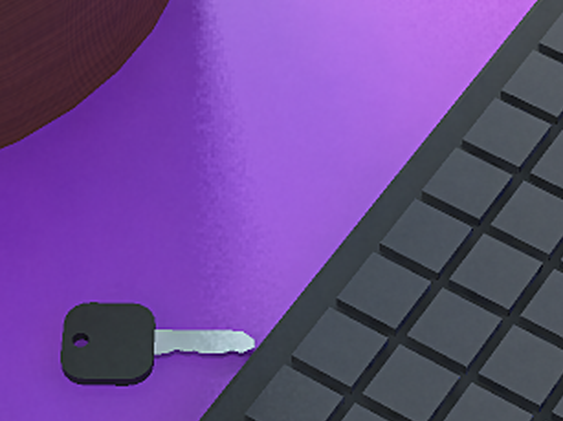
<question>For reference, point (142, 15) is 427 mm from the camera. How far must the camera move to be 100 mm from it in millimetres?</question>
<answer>That would be 327 mm.</answer>
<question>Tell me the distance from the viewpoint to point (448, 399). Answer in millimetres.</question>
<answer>The depth is 370 mm.</answer>
